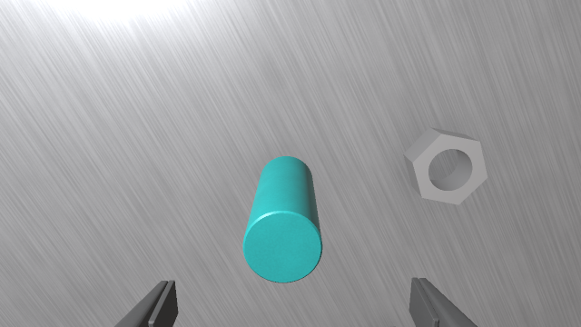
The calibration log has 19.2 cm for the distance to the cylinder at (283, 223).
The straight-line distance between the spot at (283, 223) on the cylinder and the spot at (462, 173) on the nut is 15.4 cm.
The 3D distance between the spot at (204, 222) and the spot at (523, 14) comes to 26.6 cm.
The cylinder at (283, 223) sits 19.2 cm from the camera.
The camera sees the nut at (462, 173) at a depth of 28.1 cm.
